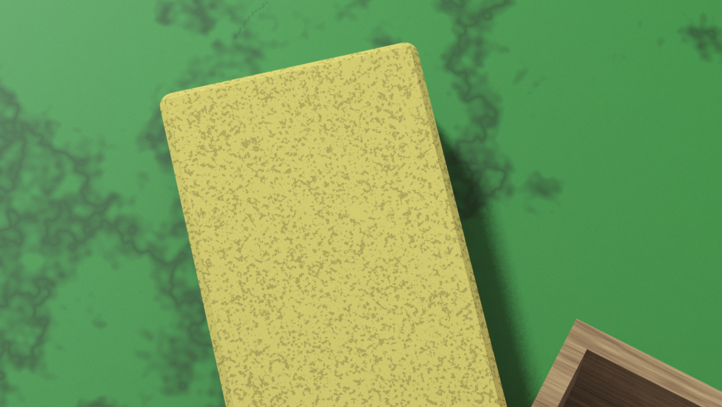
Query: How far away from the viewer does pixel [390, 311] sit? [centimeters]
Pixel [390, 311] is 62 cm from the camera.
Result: 62 cm
